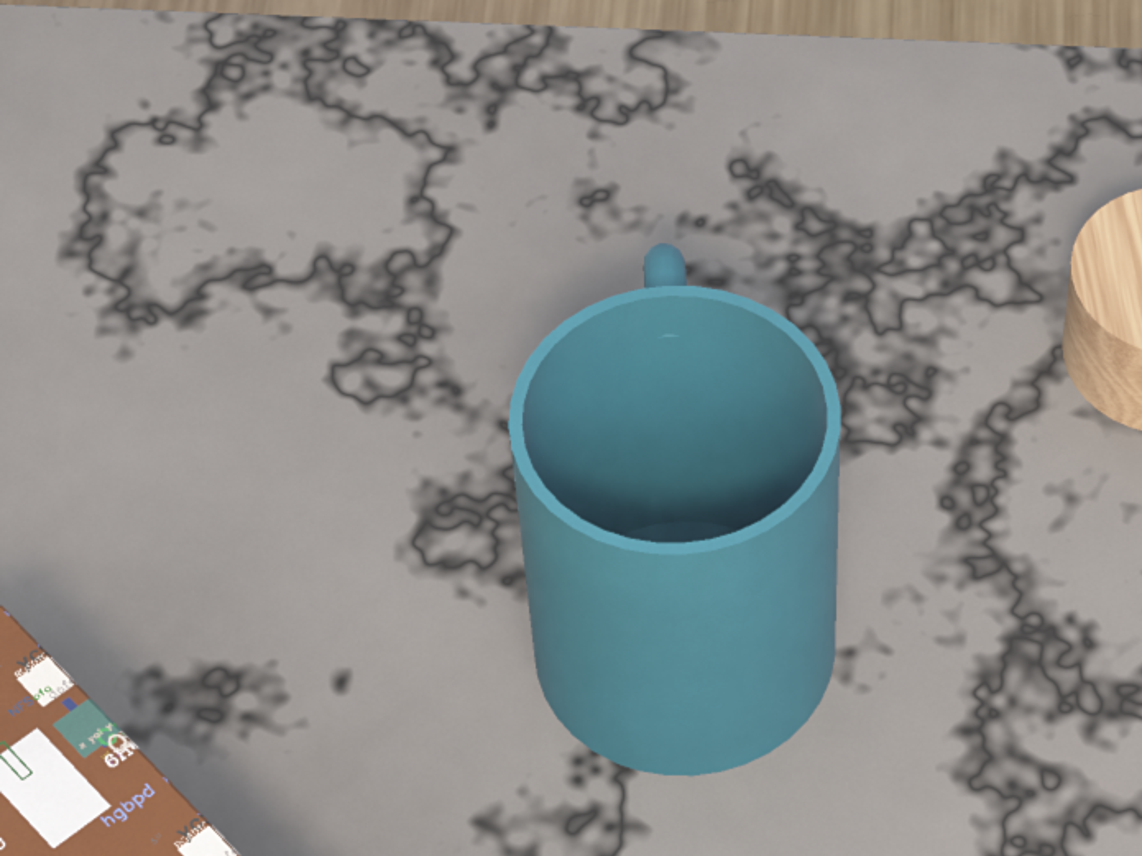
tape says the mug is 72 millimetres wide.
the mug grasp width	72 millimetres
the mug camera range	852 millimetres
